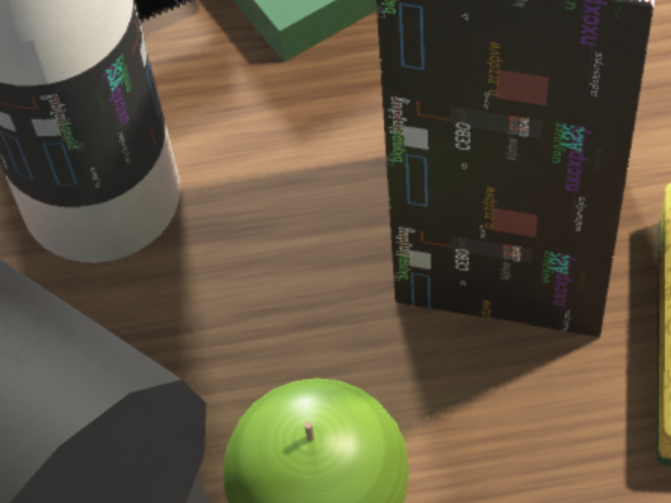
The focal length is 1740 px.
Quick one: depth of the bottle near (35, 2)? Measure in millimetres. ~526 mm.
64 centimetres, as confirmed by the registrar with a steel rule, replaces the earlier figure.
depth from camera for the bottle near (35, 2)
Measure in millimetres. 640 mm.
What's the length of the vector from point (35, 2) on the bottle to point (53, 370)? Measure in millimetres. ~184 mm.
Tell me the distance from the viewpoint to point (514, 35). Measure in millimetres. ~584 mm.
